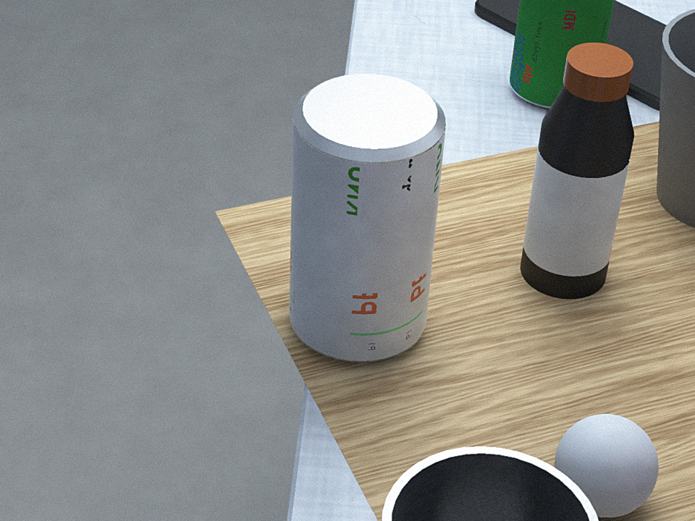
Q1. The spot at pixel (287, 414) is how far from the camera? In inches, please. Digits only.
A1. 63

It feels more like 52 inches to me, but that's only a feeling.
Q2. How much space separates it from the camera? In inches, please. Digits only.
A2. 63

